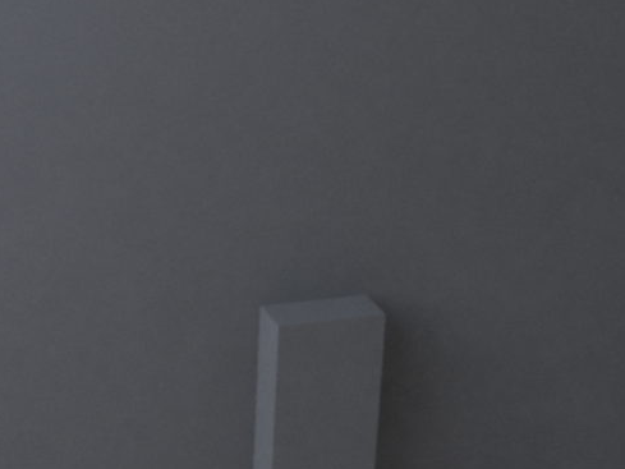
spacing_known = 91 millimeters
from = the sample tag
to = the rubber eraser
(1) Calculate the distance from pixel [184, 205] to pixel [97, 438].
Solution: 122 millimeters
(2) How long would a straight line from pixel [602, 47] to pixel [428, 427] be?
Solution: 215 millimeters
